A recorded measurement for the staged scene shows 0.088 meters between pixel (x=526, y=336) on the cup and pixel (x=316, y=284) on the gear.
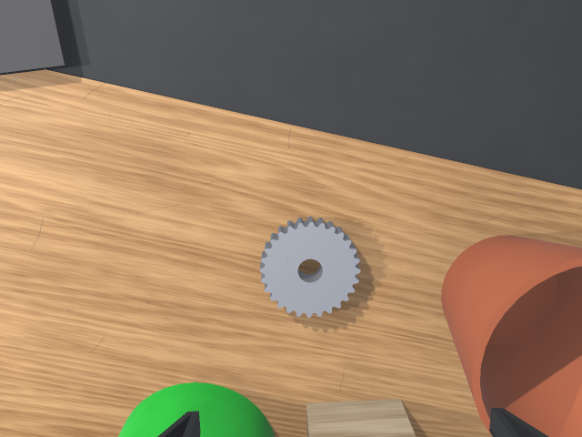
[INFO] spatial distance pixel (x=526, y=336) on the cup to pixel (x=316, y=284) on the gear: 0.088 meters.
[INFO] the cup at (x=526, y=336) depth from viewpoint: 0.189 meters.
